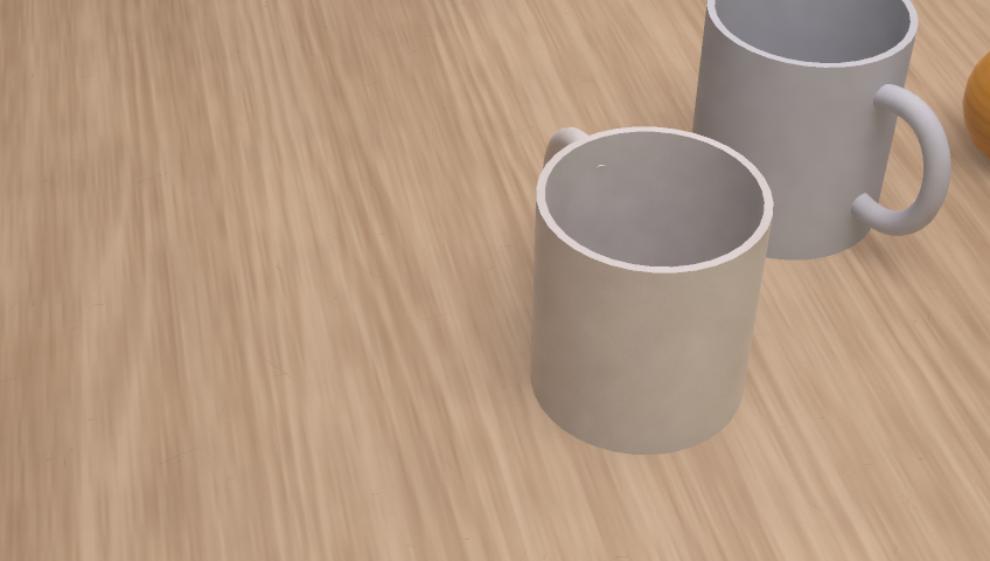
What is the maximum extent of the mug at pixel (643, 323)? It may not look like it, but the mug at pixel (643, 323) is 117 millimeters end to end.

117 millimeters.

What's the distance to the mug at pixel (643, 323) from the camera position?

498 millimeters.

